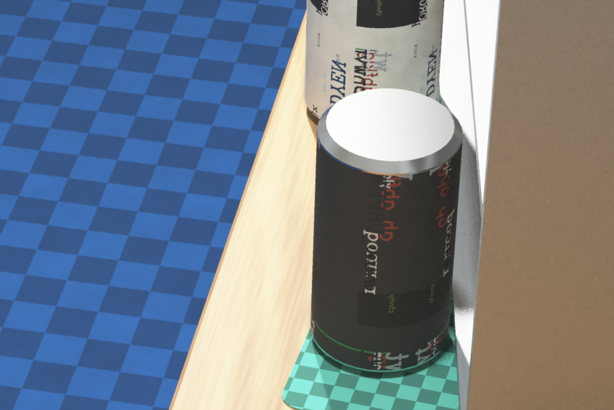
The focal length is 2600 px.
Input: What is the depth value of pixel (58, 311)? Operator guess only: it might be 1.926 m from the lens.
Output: 2.58 m
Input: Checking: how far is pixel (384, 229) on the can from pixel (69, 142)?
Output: 1.675 m
